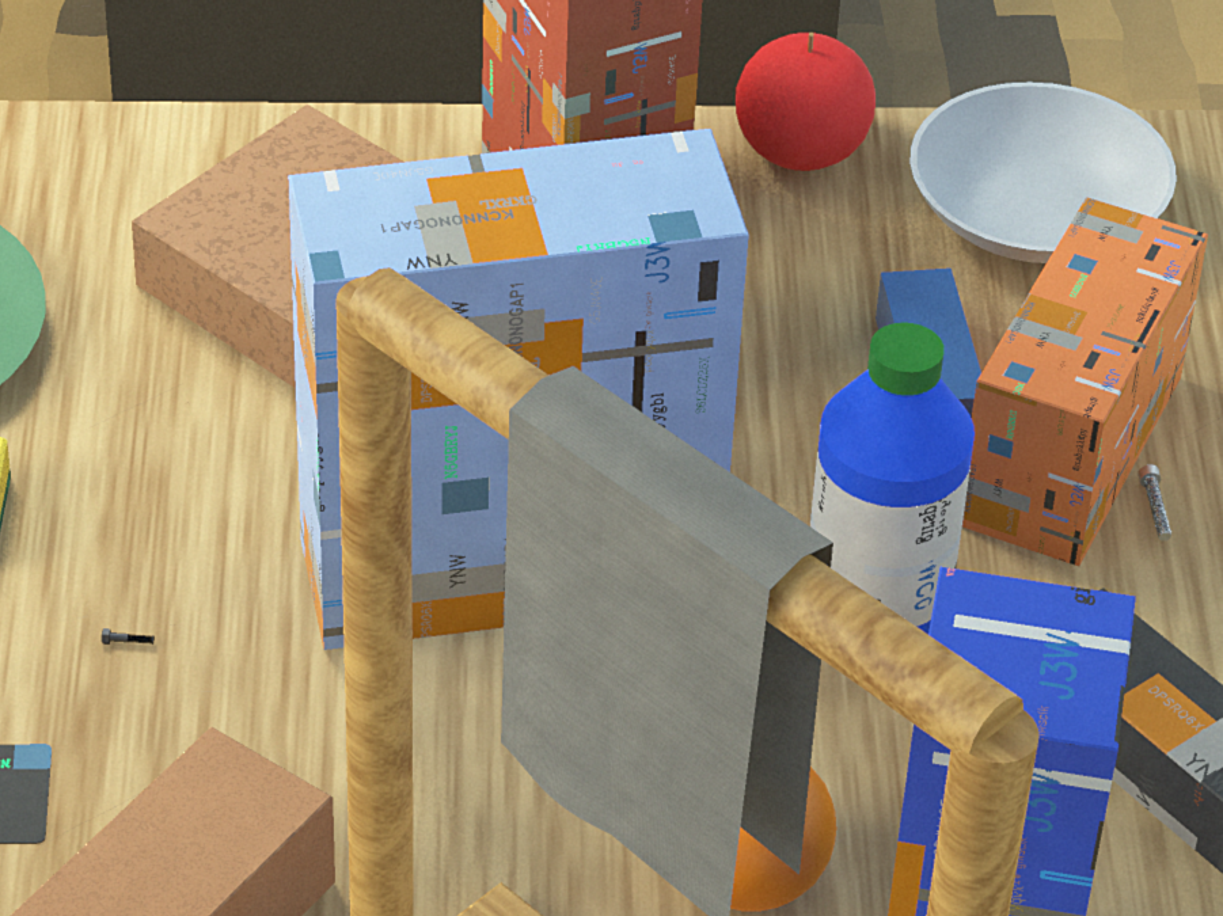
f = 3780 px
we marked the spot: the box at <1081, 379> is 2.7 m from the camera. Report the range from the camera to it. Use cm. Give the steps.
Depth = 270.0 cm (given)
No estimate is needed, so the answer is 270.0 cm.
